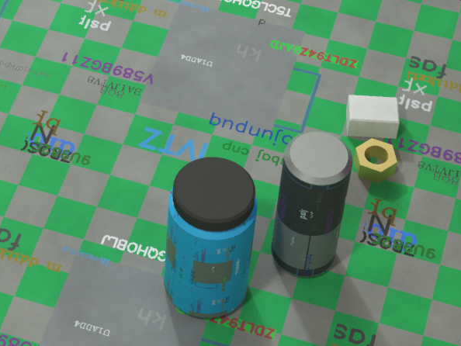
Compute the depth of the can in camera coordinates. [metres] 1.32 meters.
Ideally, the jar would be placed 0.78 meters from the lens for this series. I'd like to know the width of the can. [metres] 0.05 meters.
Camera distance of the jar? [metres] 1.29 meters.
